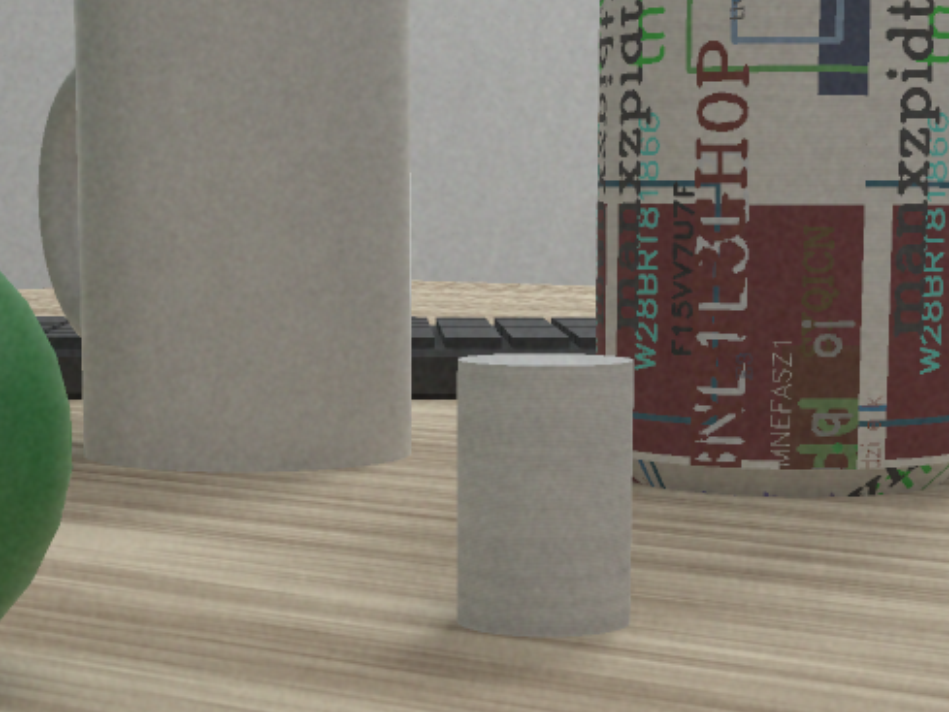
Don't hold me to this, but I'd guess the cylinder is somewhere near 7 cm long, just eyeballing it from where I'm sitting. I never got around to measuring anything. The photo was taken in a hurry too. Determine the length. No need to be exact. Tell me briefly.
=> Along its longest axis, the cylinder measures 4 cm.
